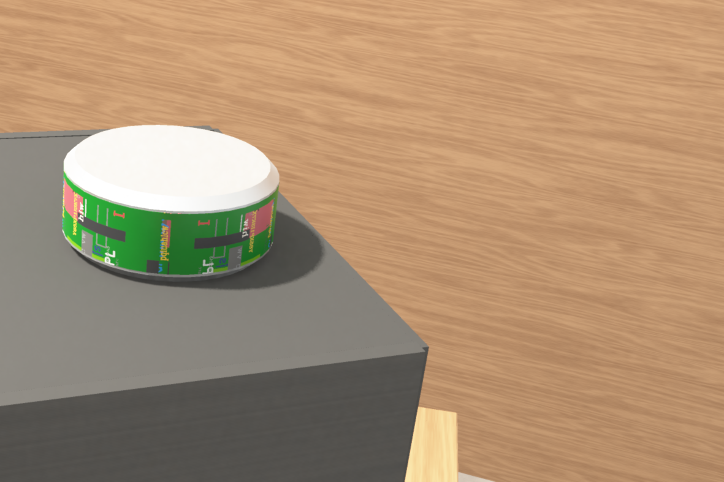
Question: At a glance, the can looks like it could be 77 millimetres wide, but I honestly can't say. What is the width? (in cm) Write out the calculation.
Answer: Depth: about 44.2 cm
Edge pixels: (63, 198), (275, 208)
Span in pixels = sqrt((275 - 63)^2 + (208 - 198)^2) = 212 px
Focal length: about 1150 px
Actual span = depth * span in pixels / focal length = 44.2 * 212 / 1150 = 8.1 cm
